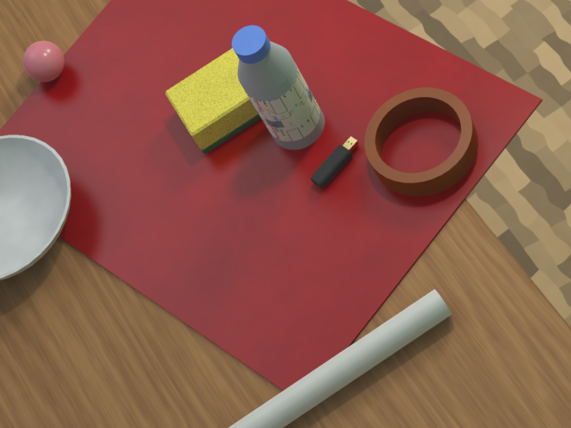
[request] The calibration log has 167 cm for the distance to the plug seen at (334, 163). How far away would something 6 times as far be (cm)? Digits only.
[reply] 1002
